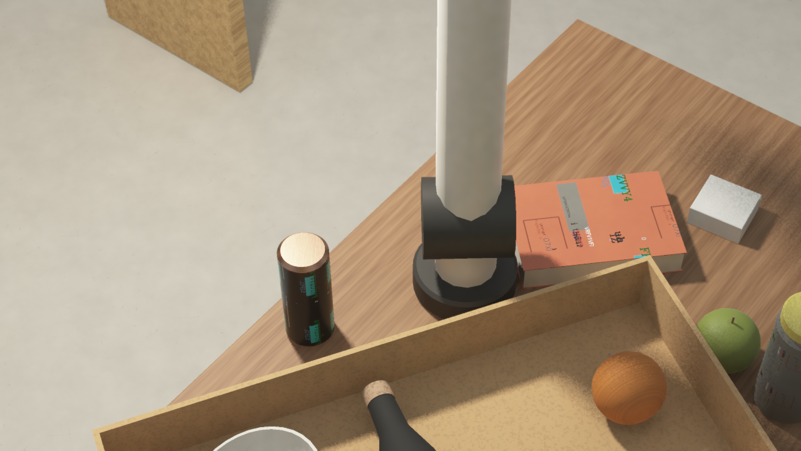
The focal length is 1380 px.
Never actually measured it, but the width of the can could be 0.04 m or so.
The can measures 0.05 m across.
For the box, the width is 0.07 m.
